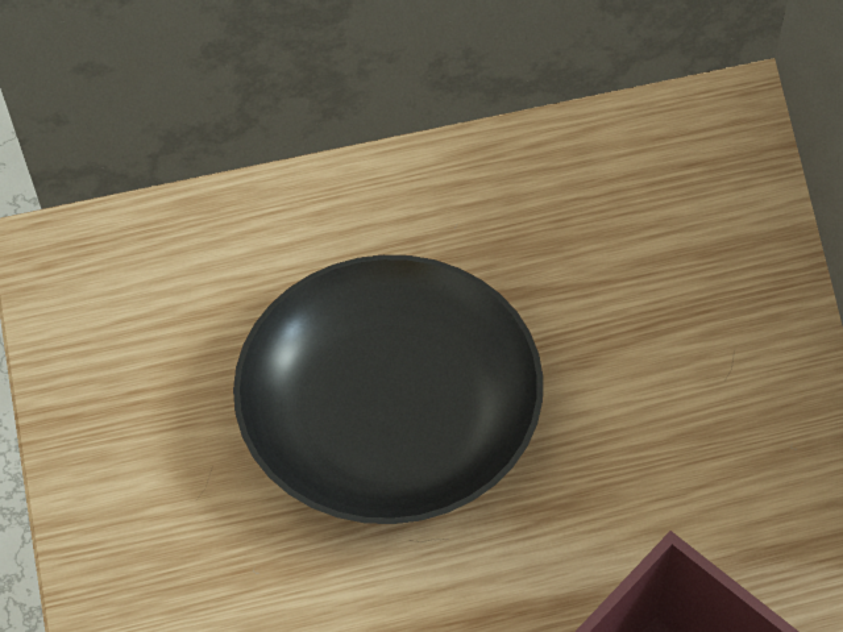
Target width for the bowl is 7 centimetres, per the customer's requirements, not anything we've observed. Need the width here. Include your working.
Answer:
Depth ≈ 84.7 cm
Edge pixels: (233, 389), (542, 389)
Size in the image = 542 - 233 = 309 px
Focal length ≈ 1840 px
Real size = depth · size in the image / focal length = 84.7 · 309 / 1840 = 14.2 cm
